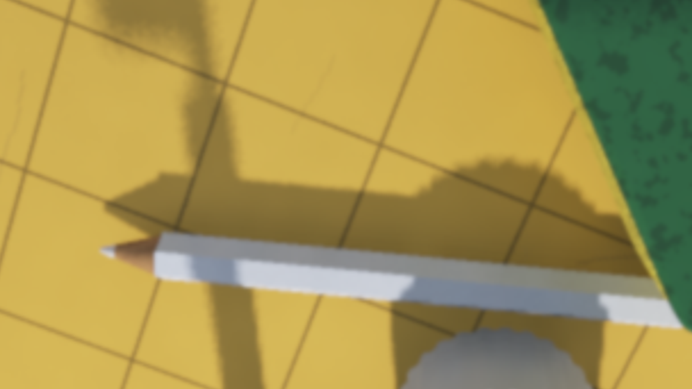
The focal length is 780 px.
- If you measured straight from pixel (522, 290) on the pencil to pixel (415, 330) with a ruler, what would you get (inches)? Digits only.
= 0.9
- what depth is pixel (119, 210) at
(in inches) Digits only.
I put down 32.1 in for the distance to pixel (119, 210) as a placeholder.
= 5.4
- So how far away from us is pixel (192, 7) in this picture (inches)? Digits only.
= 4.9
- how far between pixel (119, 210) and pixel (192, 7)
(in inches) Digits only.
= 1.4
